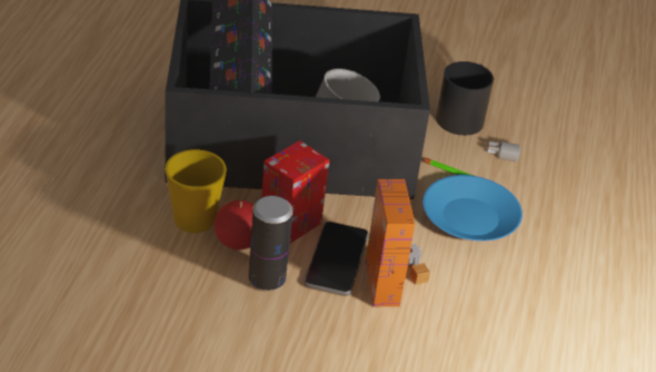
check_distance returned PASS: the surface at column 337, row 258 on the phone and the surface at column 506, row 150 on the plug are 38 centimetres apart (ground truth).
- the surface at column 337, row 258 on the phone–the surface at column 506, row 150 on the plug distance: 38 centimetres
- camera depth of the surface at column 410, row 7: 229 centimetres
